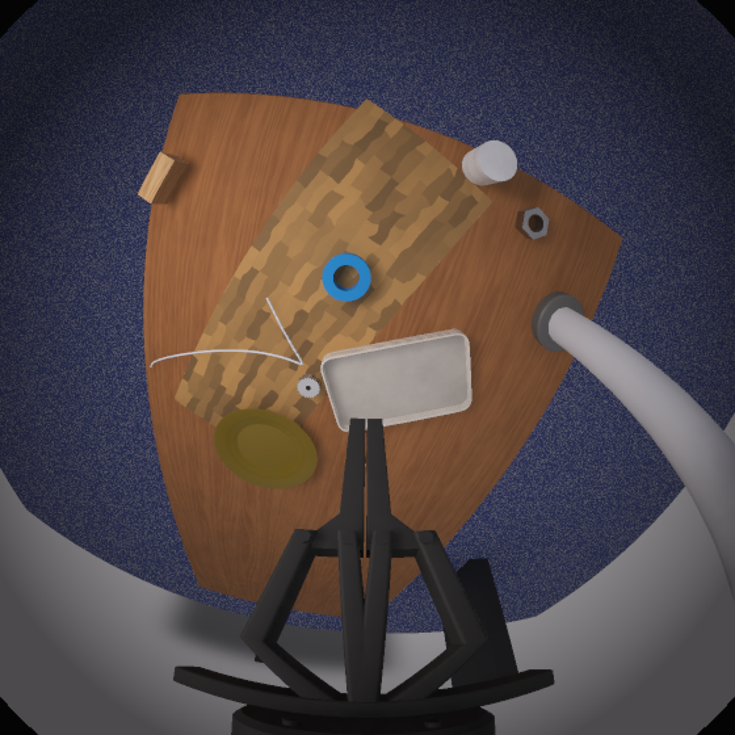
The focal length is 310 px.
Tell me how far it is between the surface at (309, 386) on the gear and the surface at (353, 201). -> 26.1 cm.
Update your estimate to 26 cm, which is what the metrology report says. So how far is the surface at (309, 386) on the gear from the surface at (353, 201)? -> 26 cm.
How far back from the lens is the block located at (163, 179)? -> 26.4 cm.
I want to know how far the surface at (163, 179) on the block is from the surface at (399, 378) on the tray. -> 41.7 cm.
